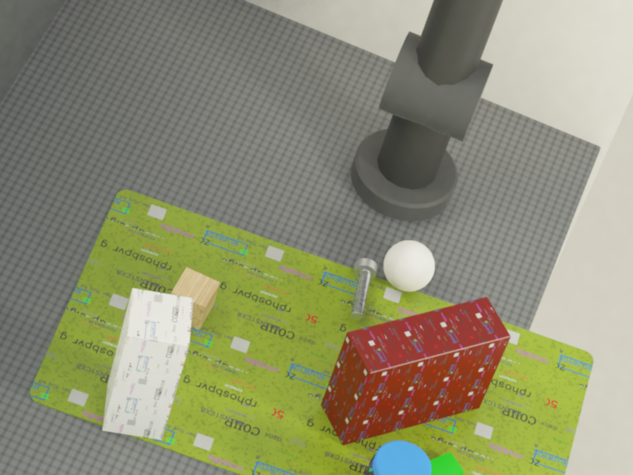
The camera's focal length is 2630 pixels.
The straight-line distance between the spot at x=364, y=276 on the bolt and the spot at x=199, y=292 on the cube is 24cm.
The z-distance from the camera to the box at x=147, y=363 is 310cm.
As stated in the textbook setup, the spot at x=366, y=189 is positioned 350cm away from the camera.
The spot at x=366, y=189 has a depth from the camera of 350cm.
